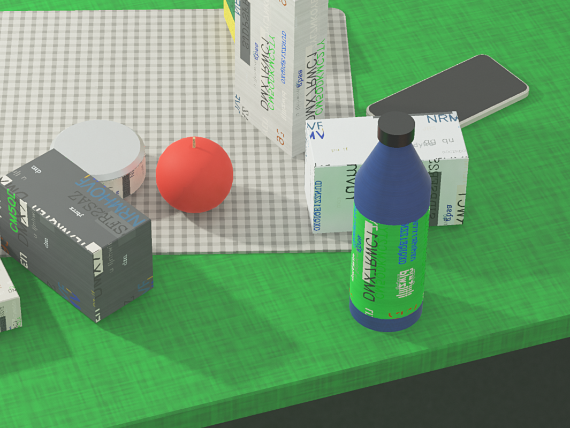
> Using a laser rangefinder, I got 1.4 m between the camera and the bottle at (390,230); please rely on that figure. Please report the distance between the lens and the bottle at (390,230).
1.4 m.
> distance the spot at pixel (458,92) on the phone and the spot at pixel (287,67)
0.16 m.
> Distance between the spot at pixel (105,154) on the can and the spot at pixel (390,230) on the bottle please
0.24 m.
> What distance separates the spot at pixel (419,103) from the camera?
1.62 m.
